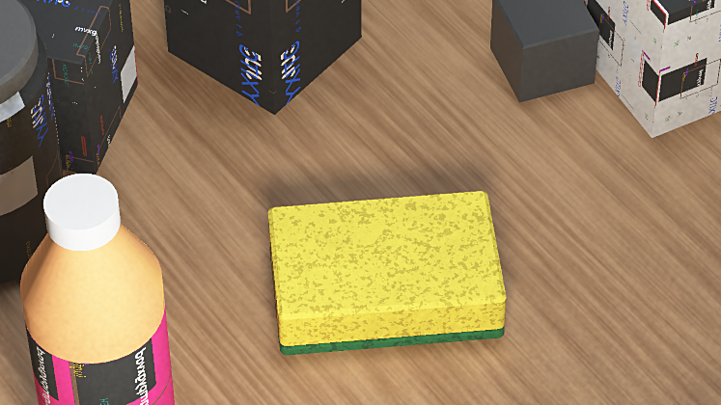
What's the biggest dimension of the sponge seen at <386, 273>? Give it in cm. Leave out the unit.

10.5

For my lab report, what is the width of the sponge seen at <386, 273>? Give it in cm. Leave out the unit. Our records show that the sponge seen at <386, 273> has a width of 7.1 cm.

7.1

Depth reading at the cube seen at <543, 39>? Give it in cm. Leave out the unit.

124.4

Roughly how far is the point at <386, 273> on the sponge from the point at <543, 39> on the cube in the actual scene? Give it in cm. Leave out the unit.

16

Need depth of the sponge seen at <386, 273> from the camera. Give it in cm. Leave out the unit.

115.9

